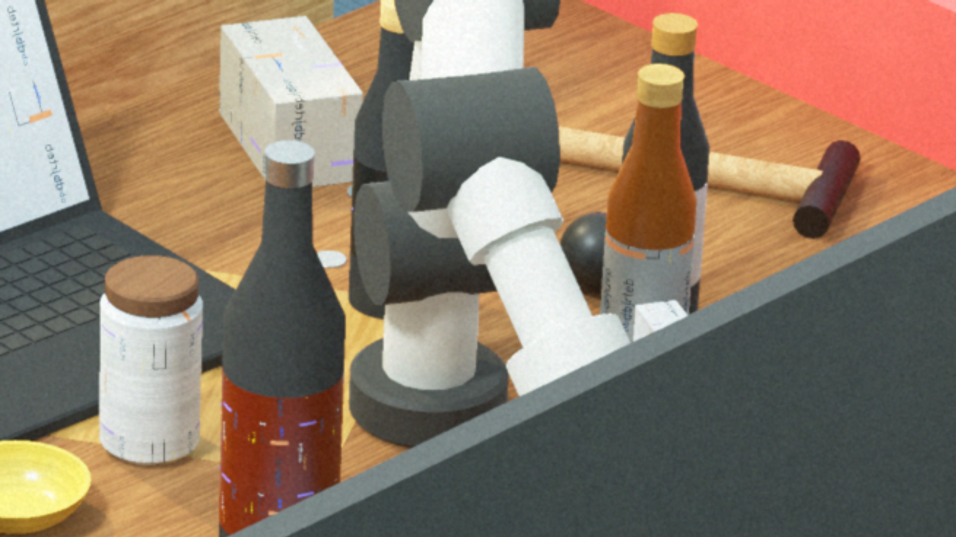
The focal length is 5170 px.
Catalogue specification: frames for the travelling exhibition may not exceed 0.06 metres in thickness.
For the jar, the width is 0.06 metres.
